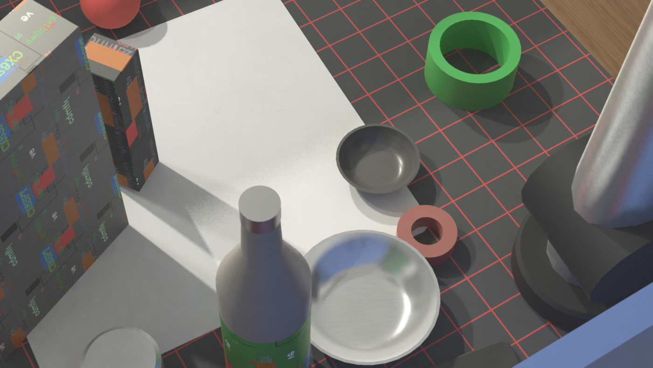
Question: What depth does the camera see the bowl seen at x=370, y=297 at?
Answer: It's 1.068m away.

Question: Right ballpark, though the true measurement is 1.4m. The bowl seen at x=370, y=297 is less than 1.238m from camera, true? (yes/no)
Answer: No

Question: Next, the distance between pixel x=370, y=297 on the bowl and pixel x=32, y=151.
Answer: Straight line: 0.47m.

